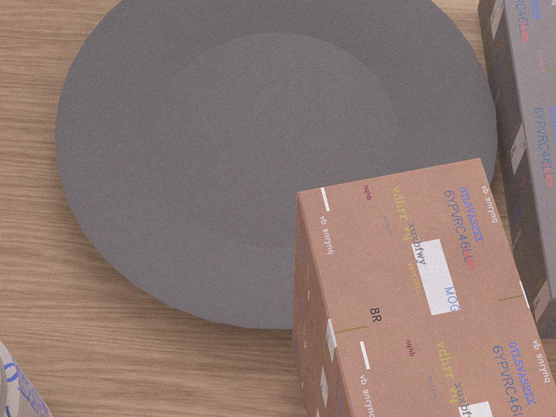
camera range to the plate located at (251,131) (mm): 568
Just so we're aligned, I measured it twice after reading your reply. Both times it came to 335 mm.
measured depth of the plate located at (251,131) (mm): 335
